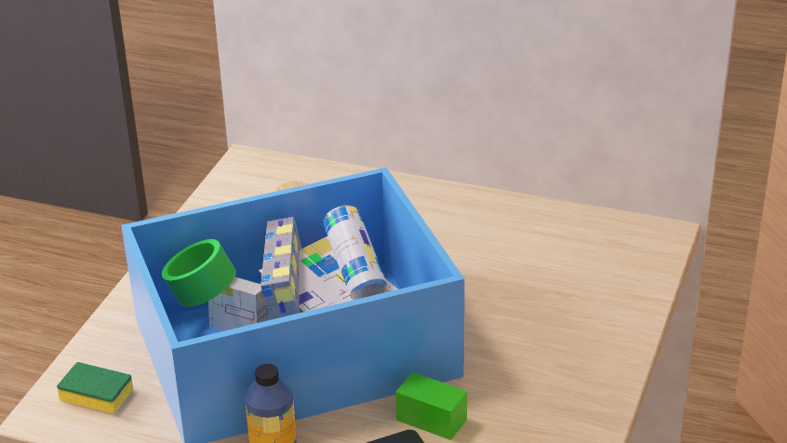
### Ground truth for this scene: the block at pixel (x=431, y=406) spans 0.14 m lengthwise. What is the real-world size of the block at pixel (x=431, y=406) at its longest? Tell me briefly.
The longest visible dimension of the block at pixel (x=431, y=406) is 0.14 m.

